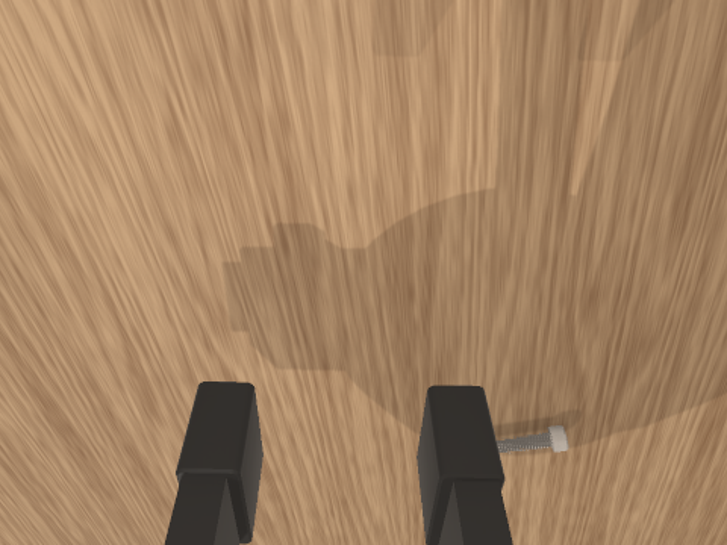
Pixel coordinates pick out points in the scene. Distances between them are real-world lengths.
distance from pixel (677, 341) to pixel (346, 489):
14.2 cm
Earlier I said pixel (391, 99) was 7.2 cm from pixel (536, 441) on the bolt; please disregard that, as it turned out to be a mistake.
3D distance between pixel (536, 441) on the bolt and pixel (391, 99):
14.2 cm
